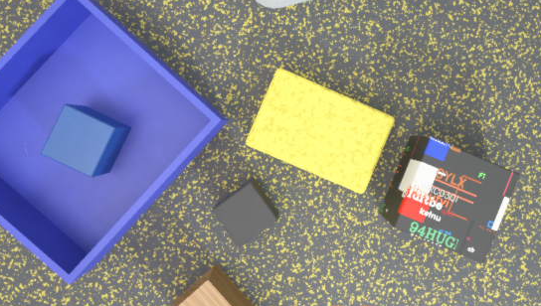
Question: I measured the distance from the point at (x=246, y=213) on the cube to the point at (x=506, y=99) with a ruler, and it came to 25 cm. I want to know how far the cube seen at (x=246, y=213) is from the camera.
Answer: 40.9 cm

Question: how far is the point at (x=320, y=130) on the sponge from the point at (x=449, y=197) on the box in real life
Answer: 11.3 cm

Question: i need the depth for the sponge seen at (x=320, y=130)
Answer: 40.9 cm

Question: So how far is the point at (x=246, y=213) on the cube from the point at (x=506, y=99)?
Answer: 25 cm

